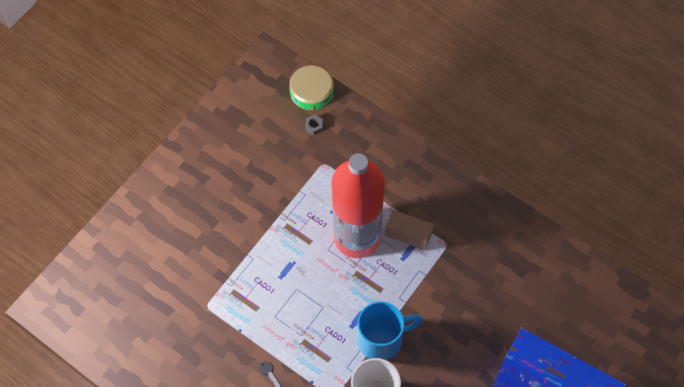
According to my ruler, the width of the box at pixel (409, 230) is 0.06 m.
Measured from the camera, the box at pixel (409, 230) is 2.52 m away.
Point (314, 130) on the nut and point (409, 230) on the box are 0.35 m apart.
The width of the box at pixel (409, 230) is 0.06 m.
